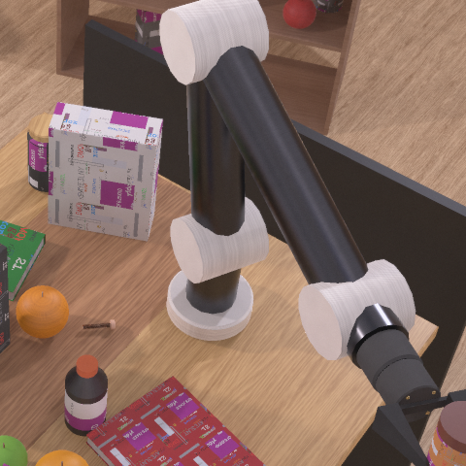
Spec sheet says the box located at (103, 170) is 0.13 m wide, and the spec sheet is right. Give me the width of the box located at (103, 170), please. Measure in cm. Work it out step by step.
True size ≈ 13.0 cm (your figure)
Answer: 13.0 cm
